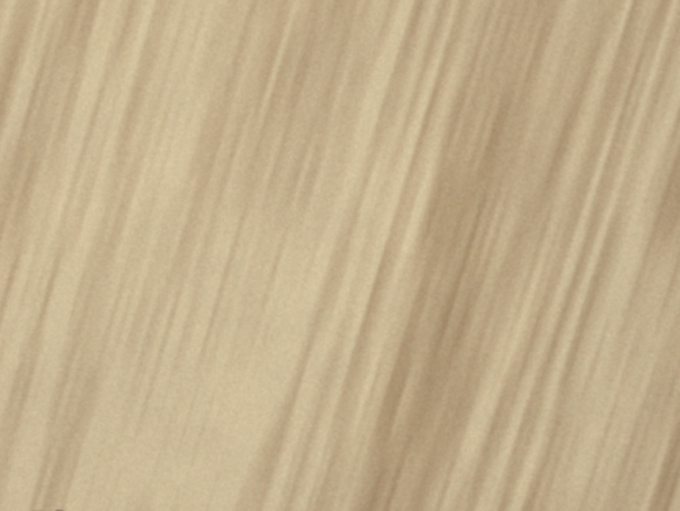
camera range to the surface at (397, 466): 8.7 inches.
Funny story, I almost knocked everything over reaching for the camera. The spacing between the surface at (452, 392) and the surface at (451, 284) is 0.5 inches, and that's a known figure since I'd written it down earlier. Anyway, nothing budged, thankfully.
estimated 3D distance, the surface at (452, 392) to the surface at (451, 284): 0.5 inches.
